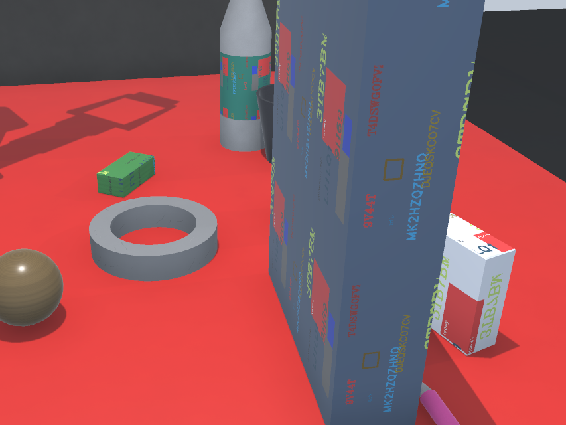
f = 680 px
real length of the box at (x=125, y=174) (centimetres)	7.3
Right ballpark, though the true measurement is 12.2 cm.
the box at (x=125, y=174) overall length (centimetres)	12.2
